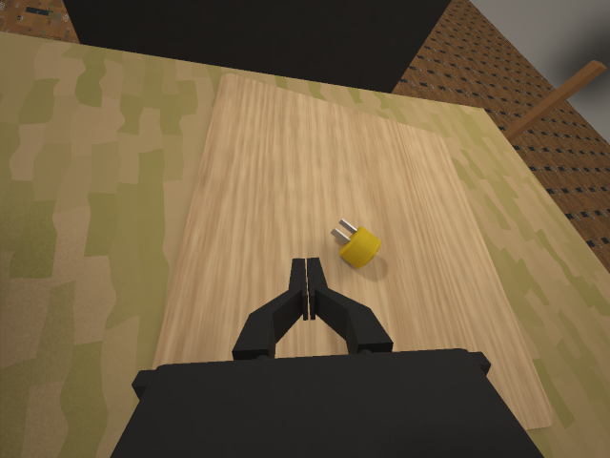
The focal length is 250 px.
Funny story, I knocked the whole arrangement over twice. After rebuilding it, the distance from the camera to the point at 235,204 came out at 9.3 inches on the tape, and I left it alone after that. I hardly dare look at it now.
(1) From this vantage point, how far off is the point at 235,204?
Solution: 9.3 inches
